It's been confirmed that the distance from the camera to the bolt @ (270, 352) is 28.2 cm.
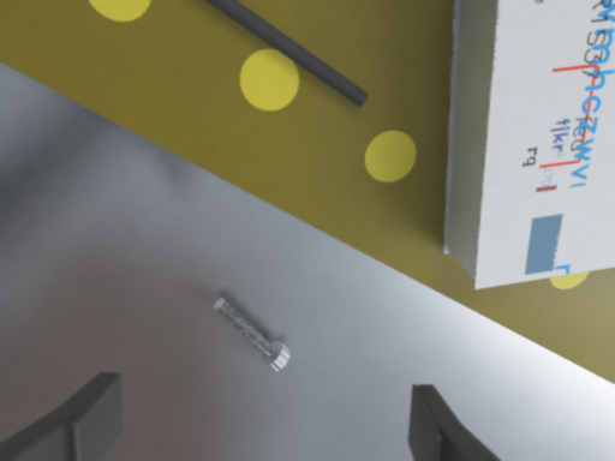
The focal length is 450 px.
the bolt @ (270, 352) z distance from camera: 28.2 cm
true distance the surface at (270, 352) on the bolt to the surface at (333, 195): 10.7 cm
